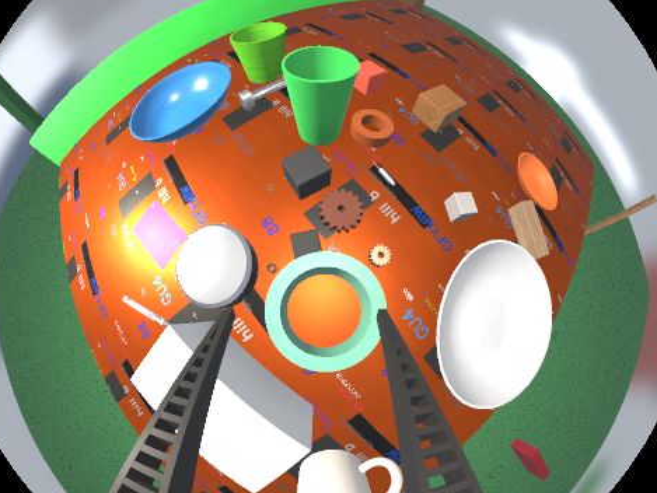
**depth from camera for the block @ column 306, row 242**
22.3 cm

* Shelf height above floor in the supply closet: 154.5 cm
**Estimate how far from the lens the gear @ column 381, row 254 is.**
24.5 cm

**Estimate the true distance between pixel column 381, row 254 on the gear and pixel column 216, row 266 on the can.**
16.7 cm

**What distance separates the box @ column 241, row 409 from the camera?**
12.7 cm

